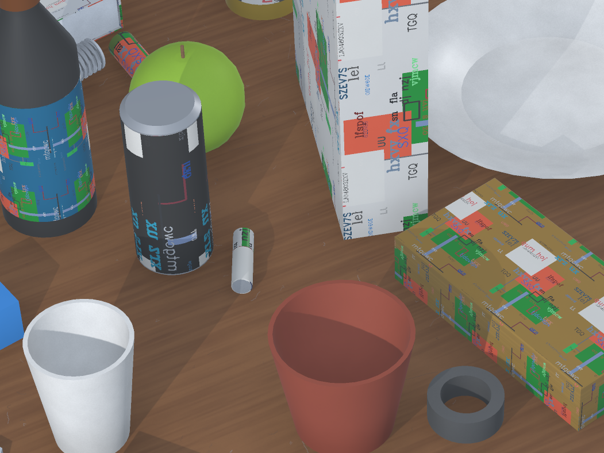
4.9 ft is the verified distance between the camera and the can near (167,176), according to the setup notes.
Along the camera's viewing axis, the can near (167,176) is 4.9 ft out.
